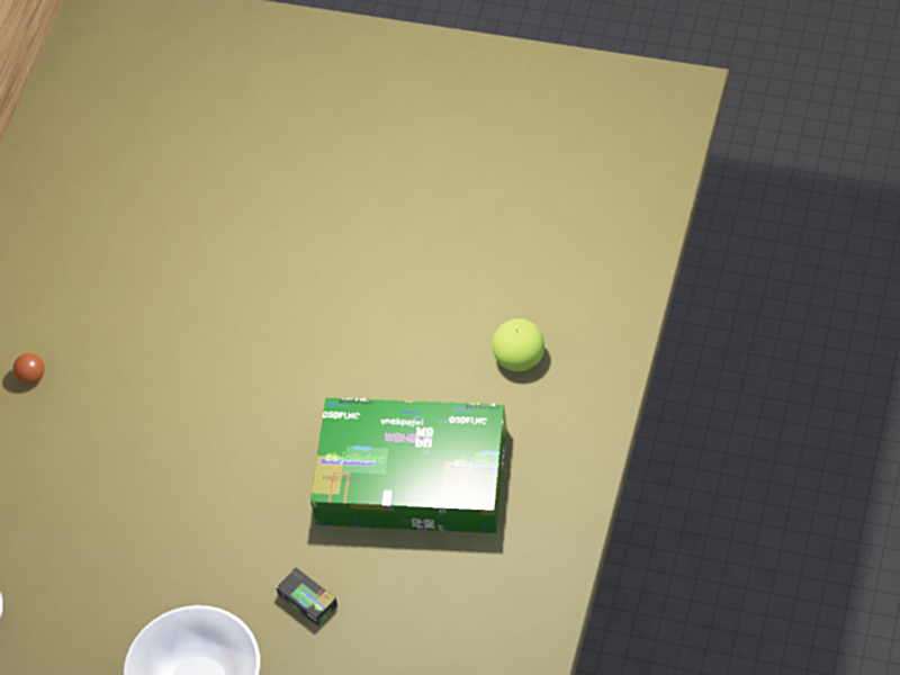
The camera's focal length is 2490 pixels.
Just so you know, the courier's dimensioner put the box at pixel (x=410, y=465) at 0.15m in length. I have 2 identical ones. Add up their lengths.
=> 0.3m
